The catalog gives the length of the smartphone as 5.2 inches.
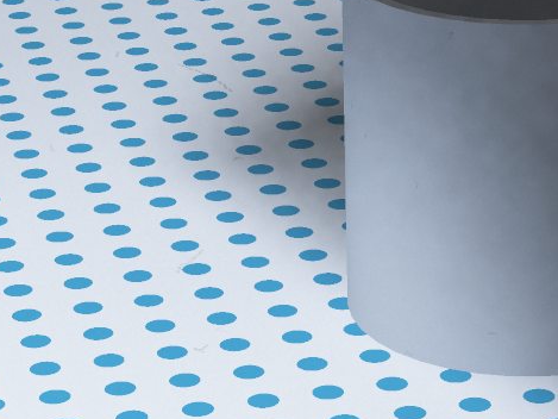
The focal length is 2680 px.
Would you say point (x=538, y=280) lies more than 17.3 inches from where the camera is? Yes.
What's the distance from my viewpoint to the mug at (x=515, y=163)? ~23.6 inches.
